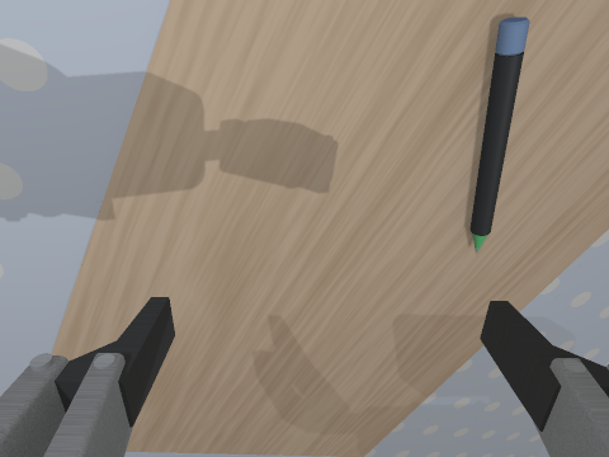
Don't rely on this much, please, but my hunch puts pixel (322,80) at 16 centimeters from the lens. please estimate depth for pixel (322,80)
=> It's 15.7 centimeters away.
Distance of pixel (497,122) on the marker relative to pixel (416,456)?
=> Close to 39.2 centimeters.
